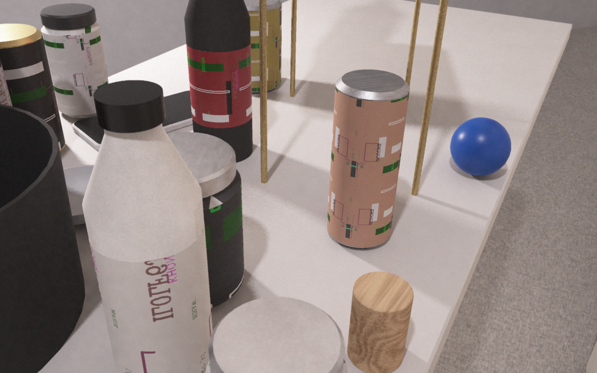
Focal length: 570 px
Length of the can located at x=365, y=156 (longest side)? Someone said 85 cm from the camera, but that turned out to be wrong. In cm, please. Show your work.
Distance from the camera ≈ 43.3 cm
Edges: (361, 248), (373, 69)
Span in the image = √((373 - 361)² + (248 - 69)²) = 179 px
Physical span = distance from the camera · span in the image / focal length = 43.3 · 179 / 570 = 13.6 cm
